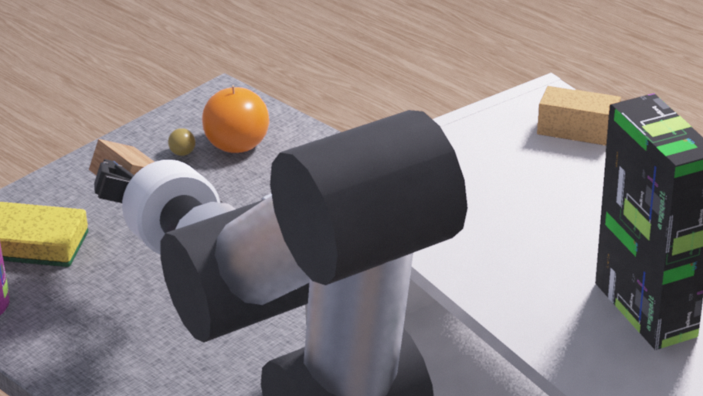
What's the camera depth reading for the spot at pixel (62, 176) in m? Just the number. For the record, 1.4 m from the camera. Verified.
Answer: 1.4
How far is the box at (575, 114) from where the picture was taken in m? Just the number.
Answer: 1.12
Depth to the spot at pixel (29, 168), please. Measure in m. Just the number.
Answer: 2.36
